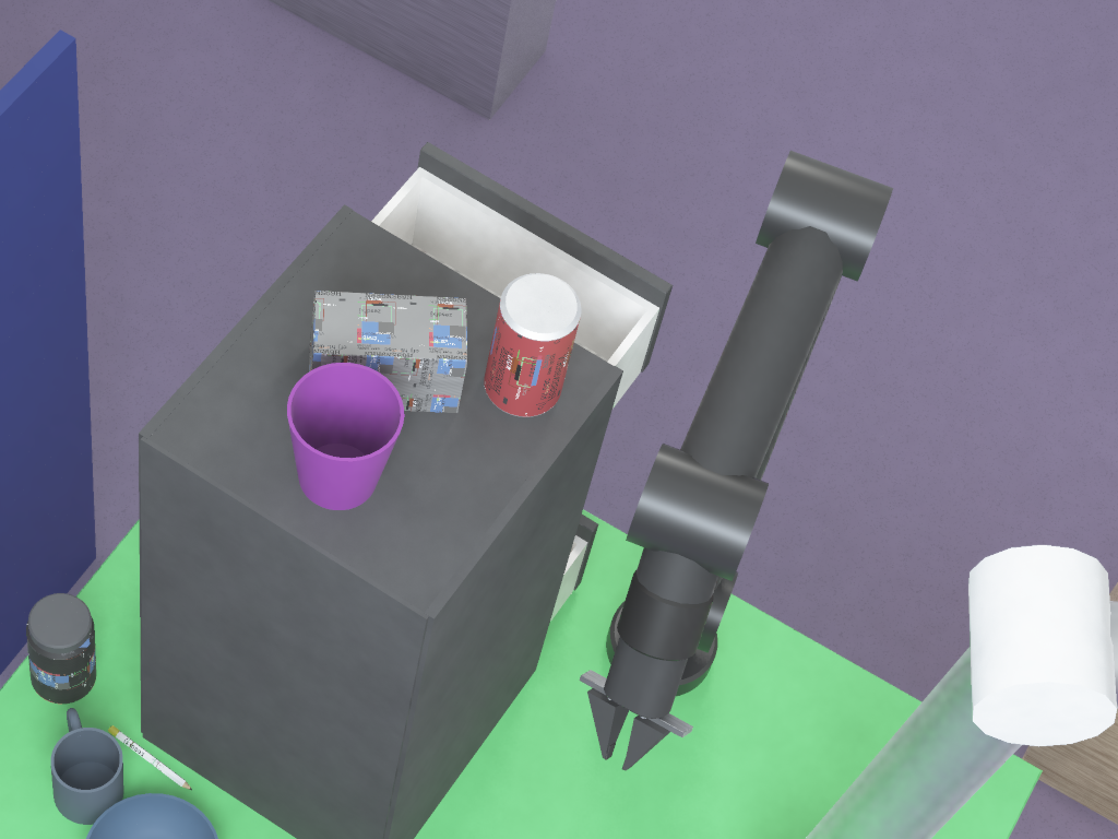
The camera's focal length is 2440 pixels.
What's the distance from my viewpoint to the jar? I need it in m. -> 2.36m
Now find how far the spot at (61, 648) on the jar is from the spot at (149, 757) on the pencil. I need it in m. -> 0.16m
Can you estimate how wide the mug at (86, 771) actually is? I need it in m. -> 0.07m
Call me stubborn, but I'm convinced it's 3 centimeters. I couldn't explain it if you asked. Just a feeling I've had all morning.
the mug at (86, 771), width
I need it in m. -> 0.07m
